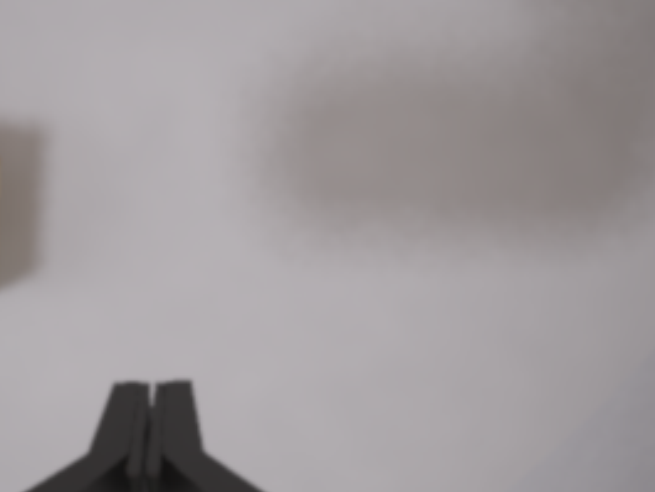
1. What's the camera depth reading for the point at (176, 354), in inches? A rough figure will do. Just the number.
9
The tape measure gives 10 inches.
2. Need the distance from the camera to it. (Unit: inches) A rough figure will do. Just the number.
10
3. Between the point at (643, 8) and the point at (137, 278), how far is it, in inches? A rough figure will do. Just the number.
10
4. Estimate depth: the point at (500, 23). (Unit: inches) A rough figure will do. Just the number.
9
